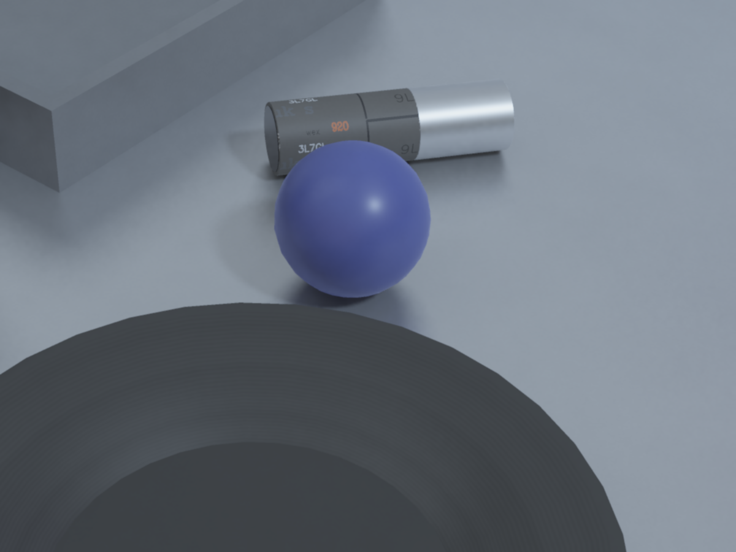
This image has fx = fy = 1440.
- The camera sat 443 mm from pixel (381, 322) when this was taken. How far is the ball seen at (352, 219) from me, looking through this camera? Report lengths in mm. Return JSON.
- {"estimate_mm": 452}
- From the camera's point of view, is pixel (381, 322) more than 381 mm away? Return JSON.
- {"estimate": true}
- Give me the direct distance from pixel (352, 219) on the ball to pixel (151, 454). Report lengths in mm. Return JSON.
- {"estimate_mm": 97}
